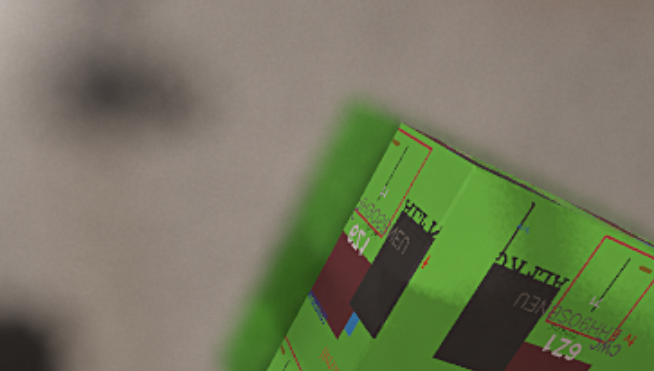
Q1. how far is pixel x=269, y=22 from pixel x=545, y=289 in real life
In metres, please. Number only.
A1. 0.106

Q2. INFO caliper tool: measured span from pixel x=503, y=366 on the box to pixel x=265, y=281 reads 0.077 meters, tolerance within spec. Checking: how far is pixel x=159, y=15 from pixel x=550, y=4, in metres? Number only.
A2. 0.116

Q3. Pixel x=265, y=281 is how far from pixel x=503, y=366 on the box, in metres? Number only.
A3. 0.077

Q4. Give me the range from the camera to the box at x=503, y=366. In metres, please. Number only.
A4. 0.186

